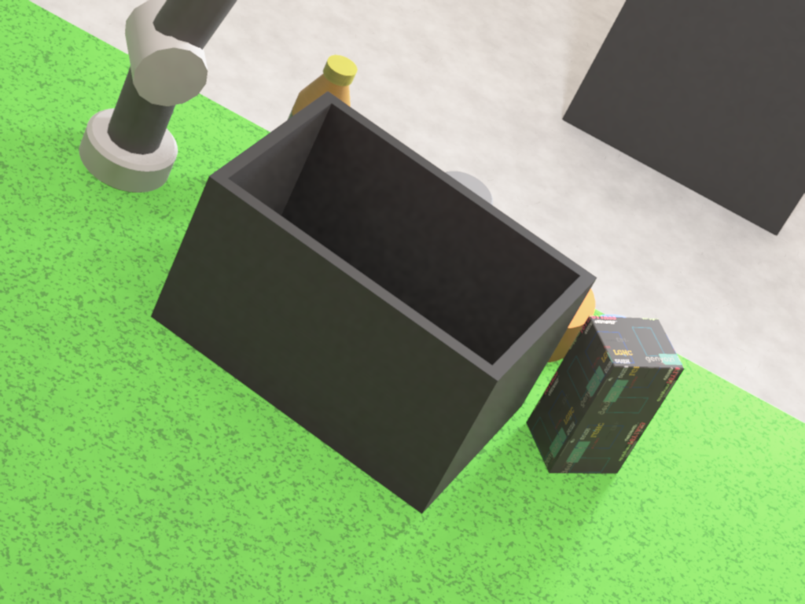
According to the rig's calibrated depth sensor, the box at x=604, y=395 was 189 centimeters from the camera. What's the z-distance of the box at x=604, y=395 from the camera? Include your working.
Distance = 189.0 cm (as stated)
So the depth is 189.0 cm.
